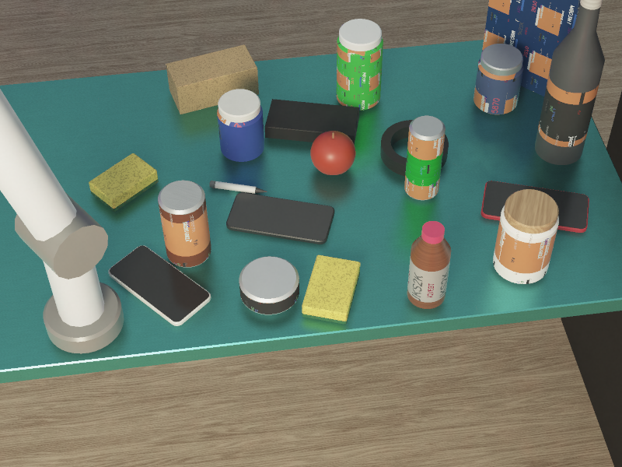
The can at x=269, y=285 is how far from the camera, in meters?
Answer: 1.53 meters from the camera.
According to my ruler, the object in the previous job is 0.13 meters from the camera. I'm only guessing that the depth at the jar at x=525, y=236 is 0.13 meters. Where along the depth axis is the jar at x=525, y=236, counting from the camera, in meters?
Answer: The depth is 1.49 meters.
